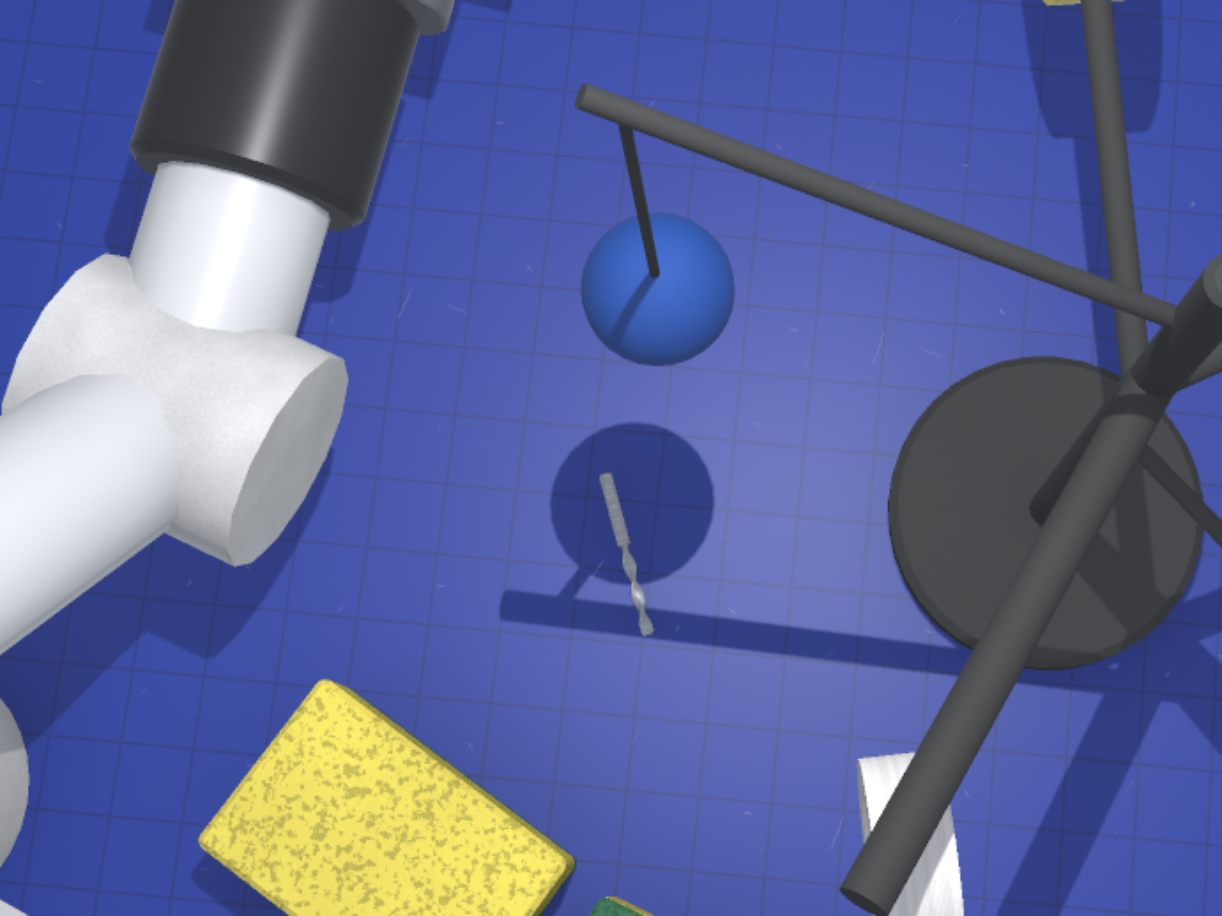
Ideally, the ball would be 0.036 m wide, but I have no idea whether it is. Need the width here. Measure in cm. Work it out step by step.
Distance from the camera ≈ 53.6 cm
Edge pixels: (603, 236), (711, 343)
Apparent size = √((711 - 603)² + (343 - 236)²) = 152 px
Focal length ≈ 2110 px
True size = distance from the camera · apparent size / focal length = 53.6 · 152 / 2110 = 3.9 cm
